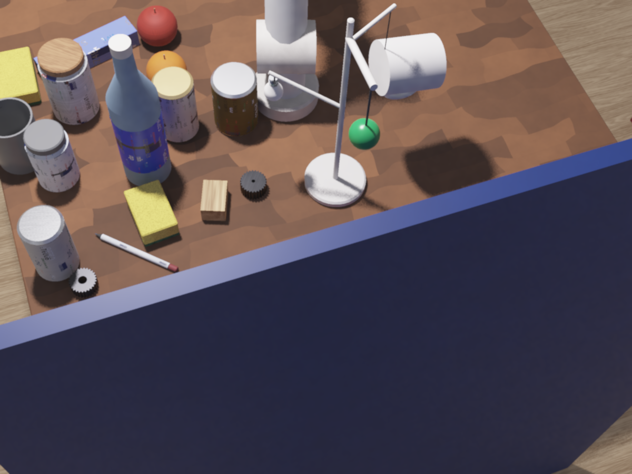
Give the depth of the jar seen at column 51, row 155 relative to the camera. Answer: 1357 mm
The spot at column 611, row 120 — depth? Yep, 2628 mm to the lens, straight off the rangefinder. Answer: 2628 mm
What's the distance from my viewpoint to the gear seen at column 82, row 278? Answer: 1322 mm
